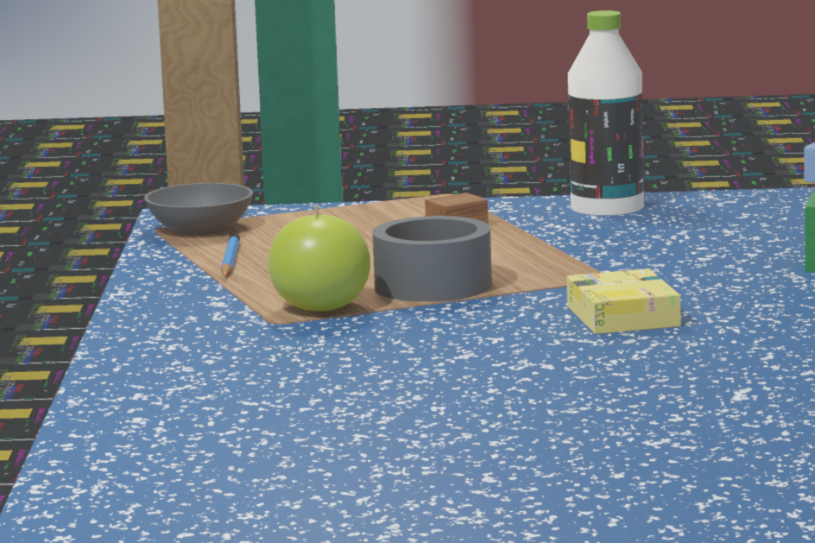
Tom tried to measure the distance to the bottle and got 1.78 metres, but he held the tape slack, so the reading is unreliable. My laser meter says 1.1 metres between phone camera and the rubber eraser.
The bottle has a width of 0.07 metres.
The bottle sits 2.45 metres from the camera.
